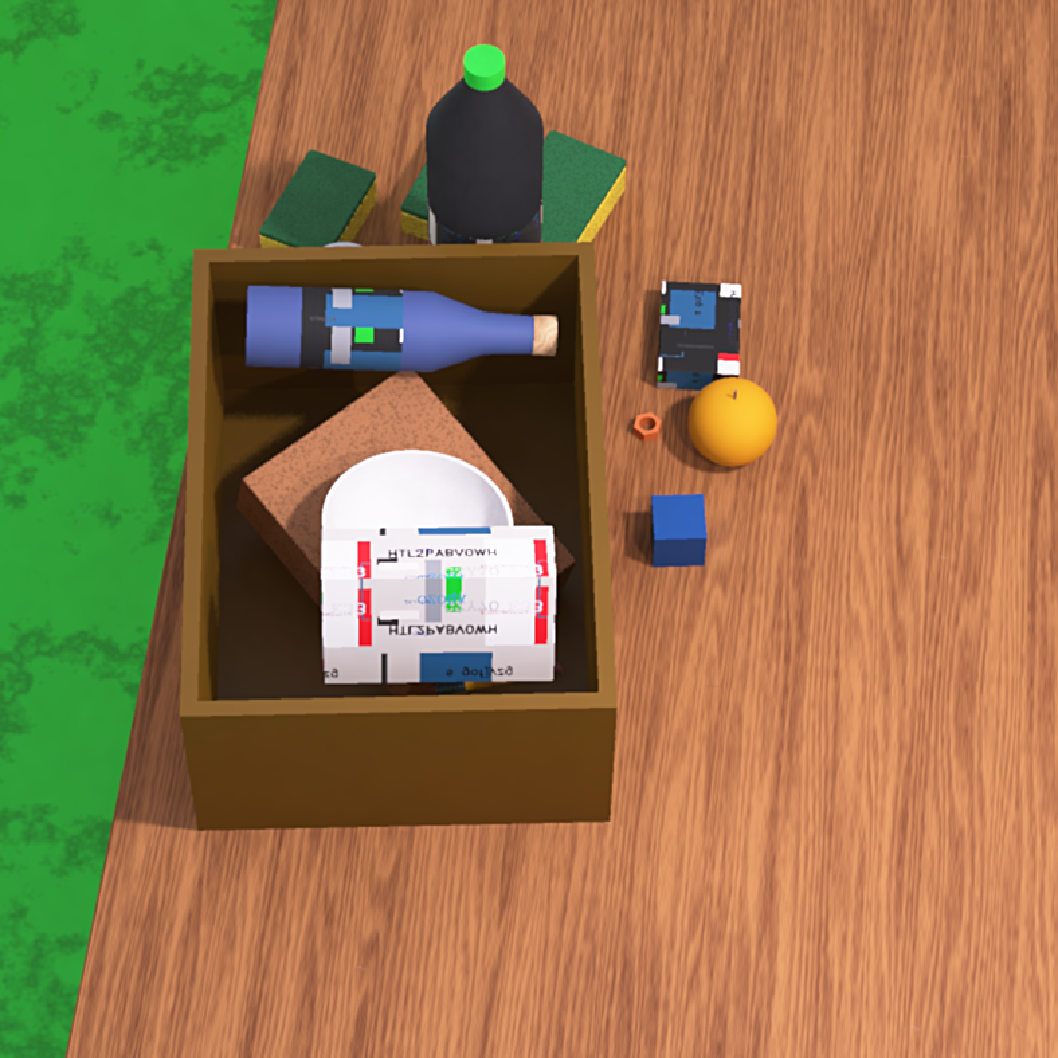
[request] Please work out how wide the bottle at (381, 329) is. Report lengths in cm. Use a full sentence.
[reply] The bottle at (381, 329) has a width of 6 cm.
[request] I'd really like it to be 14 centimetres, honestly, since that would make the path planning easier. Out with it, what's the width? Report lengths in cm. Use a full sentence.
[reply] The true width of the bottle at (381, 329) is 6 cm.
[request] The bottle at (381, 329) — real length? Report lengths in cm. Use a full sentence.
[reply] The true length of the bottle at (381, 329), not its pixel size, is 23 cm.
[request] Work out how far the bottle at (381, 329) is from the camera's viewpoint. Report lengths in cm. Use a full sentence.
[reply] The range from the camera to the bottle at (381, 329) is 250 cm.
